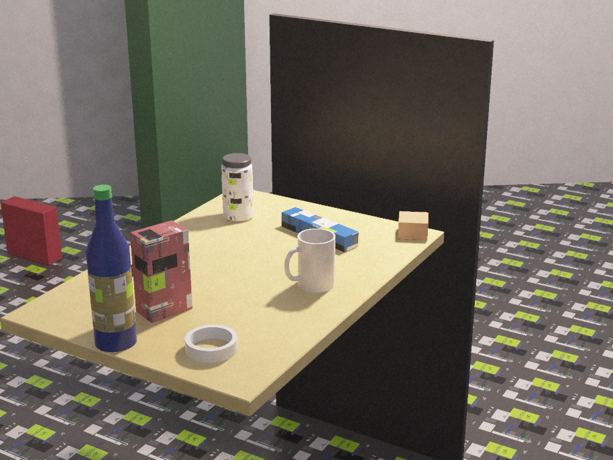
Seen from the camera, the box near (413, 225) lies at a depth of 7 feet.
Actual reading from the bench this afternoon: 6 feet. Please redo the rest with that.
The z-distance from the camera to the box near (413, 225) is 6 feet.
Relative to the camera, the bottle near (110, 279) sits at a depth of 5 feet.
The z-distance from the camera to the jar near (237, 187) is 6 feet.
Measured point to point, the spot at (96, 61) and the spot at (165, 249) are 7 feet apart.
